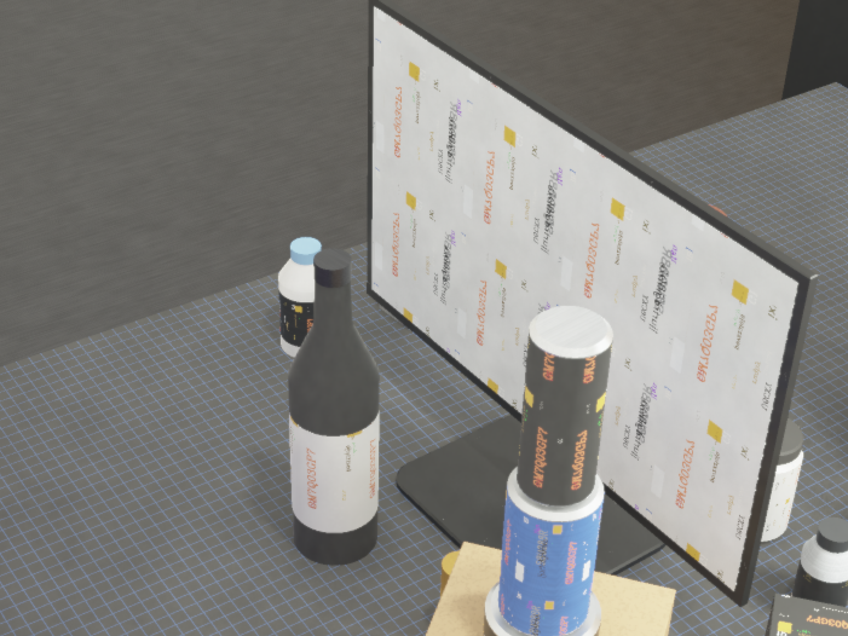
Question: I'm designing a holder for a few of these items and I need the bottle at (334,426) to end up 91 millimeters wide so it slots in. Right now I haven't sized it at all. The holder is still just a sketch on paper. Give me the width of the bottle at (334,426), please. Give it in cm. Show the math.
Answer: Depth: about 135.9 cm
Endpoints: (289, 406), (378, 406)
Size in pixels = 378 - 289 = 89 px
Focal length: about 1650 px
Actual size = depth * size in pixels / focal length = 135.9 * 89 / 1650 = 7.3 cm
